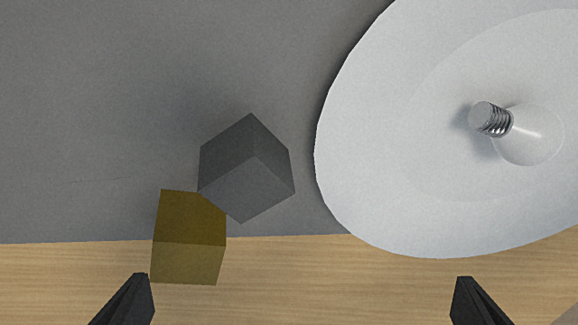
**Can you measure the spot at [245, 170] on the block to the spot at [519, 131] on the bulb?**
about 15 cm

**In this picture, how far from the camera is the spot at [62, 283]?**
about 33.2 cm

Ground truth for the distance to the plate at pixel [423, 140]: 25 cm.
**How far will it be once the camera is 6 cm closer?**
19 cm

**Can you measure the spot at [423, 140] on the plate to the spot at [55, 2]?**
about 19.9 cm

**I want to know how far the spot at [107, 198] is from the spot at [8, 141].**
about 6.1 cm

